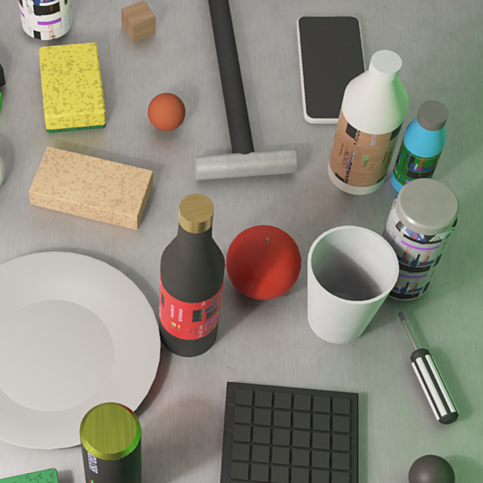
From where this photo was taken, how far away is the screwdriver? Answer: 1.134 m
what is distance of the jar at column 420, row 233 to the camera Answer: 1.092 m
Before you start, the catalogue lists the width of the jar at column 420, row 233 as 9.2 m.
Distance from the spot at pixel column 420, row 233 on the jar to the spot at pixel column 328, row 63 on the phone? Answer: 0.339 m
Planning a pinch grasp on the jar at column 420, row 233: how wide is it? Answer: Roughly 0.061 m. The 9.2 m figure must have the wrong number or unit.
